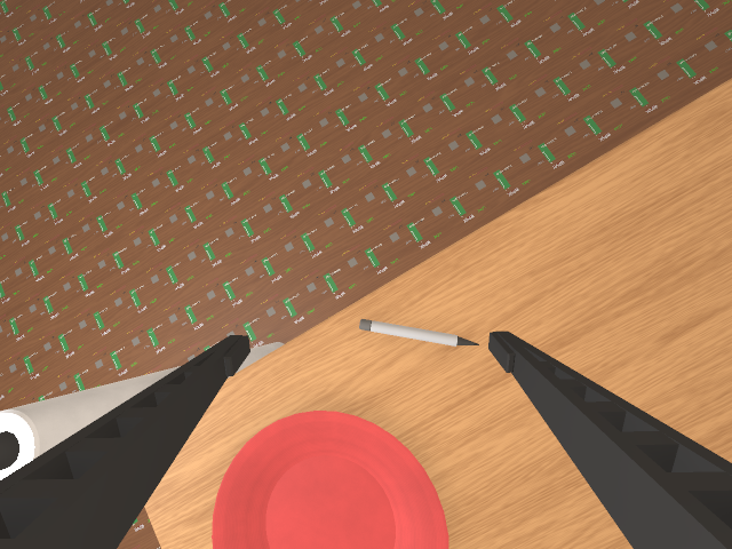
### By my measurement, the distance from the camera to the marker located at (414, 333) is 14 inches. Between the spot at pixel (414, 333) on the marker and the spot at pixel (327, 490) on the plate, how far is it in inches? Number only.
7.8

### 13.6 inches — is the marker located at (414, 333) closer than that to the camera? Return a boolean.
False

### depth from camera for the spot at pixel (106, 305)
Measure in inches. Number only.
52.8

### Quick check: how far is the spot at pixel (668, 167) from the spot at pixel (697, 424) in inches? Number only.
10.5

